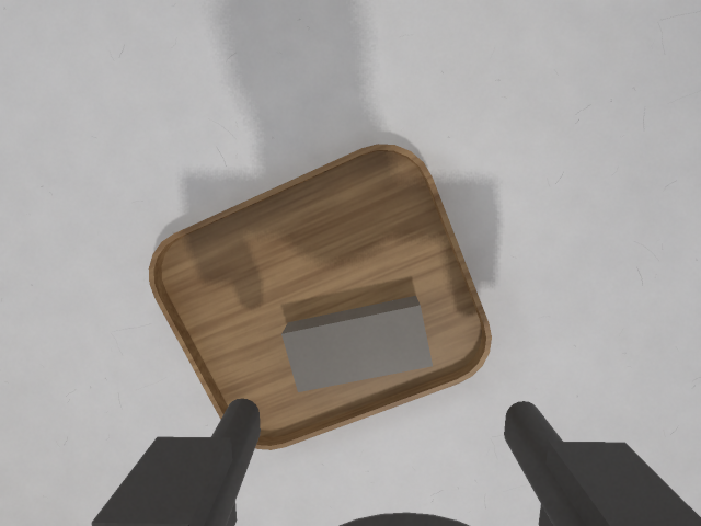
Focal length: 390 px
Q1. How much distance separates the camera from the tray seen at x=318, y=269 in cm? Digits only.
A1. 19.8

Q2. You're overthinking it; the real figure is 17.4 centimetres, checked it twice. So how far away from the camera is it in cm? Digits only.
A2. 17.4

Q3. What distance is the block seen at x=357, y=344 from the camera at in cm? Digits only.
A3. 16.6

